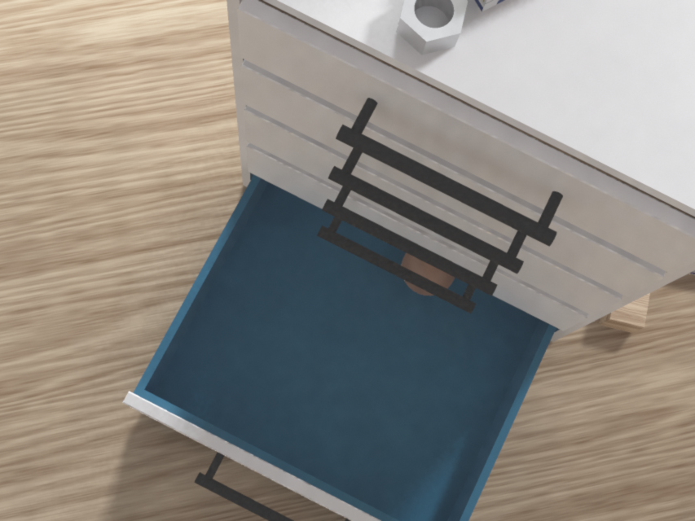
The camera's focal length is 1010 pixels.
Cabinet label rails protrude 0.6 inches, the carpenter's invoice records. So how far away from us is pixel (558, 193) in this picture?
26.7 inches or so.
